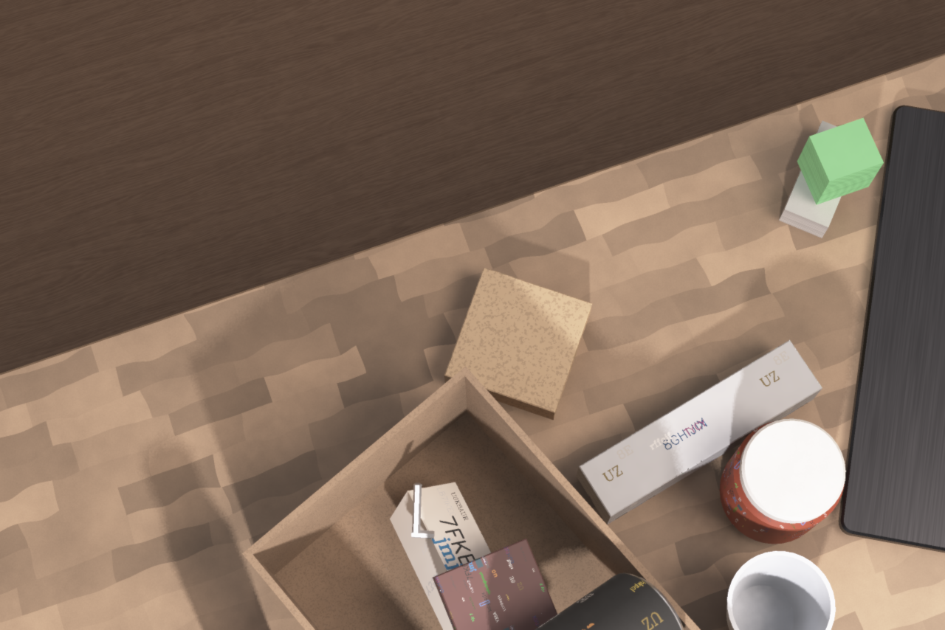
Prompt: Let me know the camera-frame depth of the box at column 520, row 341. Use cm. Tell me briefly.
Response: About 127 cm.

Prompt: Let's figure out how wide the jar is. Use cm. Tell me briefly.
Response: About 7.6 cm.

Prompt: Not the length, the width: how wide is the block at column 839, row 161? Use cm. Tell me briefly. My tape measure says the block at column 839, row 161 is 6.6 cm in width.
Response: According to the information above, 6.6 cm.

